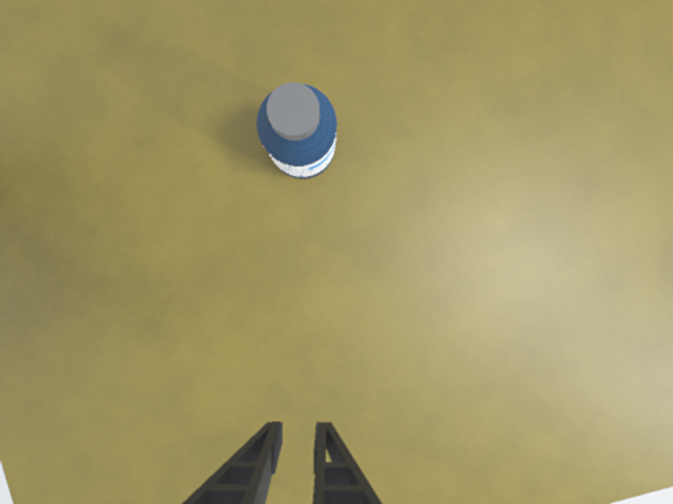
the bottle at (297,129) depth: 249 mm.
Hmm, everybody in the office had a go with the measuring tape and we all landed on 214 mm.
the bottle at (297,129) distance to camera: 214 mm.
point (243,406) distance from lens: 310 mm.
